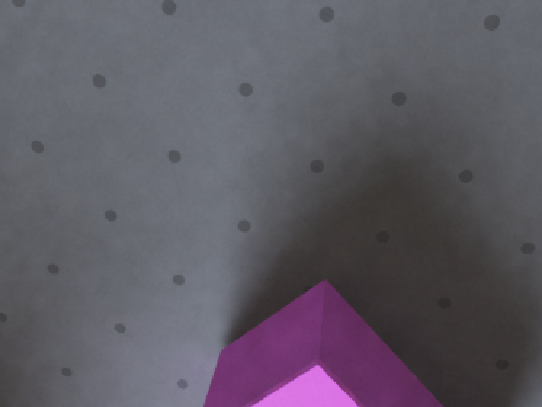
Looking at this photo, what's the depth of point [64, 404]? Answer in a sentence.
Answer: Along the camera's viewing axis, point [64, 404] is 8.1 in out.
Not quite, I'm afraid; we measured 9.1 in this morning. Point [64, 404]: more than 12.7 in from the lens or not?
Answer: nope
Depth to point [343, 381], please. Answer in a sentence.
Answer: The camera sees point [343, 381] at a depth of 6.5 in.
